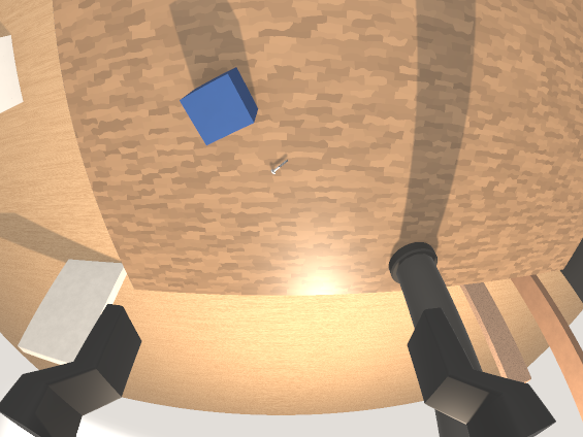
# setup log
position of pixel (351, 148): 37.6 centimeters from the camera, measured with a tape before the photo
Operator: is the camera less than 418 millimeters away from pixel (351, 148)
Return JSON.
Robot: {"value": true}
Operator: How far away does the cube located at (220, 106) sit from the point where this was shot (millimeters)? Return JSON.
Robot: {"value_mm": 282}
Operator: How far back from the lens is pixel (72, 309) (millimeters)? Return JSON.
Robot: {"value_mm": 1430}
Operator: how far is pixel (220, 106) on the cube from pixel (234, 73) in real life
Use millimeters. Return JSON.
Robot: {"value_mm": 44}
